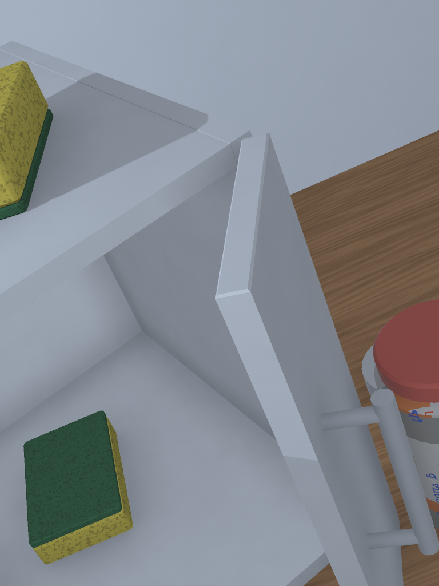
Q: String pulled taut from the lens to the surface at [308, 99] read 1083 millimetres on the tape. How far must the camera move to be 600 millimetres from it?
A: Going by the figure you gave, it's 483 millimetres.
